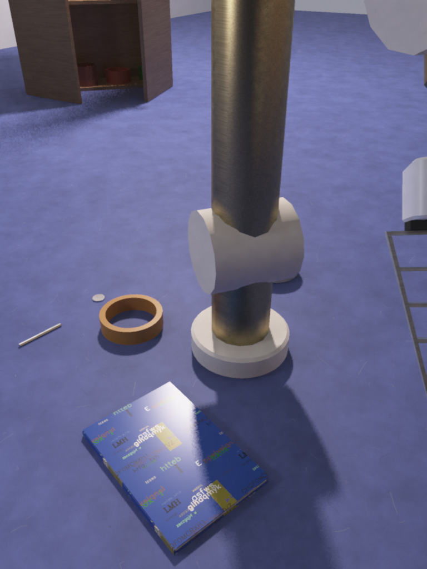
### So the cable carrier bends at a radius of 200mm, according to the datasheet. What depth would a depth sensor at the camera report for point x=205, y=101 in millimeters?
1884mm

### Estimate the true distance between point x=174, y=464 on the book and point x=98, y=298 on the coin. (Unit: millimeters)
354mm

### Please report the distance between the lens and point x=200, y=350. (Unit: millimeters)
676mm

